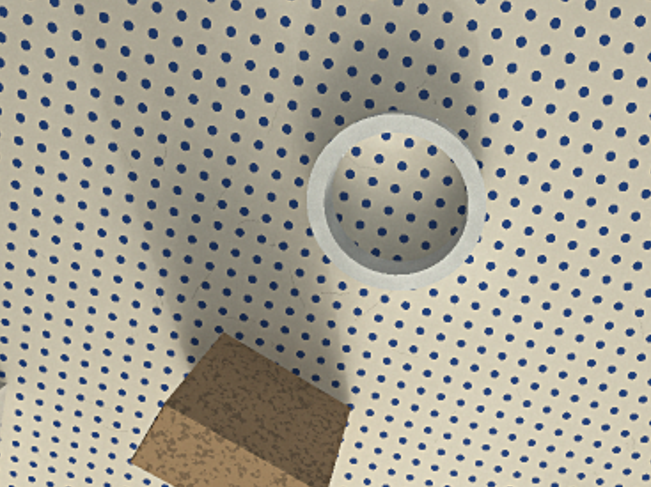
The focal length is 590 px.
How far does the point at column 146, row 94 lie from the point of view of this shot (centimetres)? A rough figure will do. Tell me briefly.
That's 34 centimetres.
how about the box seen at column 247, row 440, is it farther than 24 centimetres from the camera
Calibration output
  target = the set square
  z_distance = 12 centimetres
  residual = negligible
yes
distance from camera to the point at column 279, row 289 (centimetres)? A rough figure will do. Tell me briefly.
Roughly 36 centimetres.
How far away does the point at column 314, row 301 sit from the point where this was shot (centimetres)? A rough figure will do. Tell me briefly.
The point at column 314, row 301 sits about 36 centimetres away.
